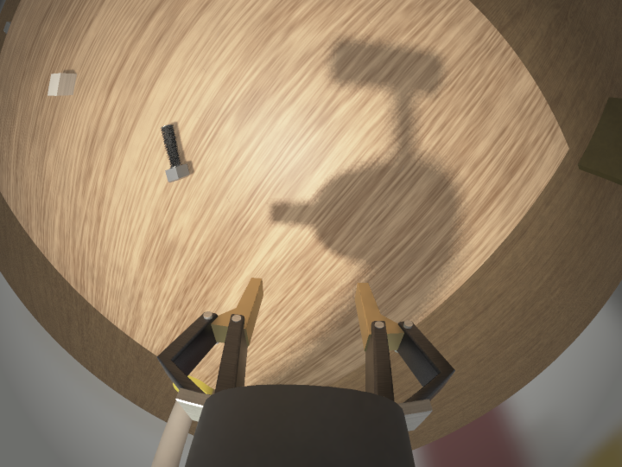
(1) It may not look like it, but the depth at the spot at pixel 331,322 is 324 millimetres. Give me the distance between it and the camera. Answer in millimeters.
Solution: 324 millimetres.
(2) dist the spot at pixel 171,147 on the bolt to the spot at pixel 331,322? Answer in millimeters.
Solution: Approx. 293 millimetres.
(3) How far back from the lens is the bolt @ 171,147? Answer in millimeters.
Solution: Approx. 219 millimetres.
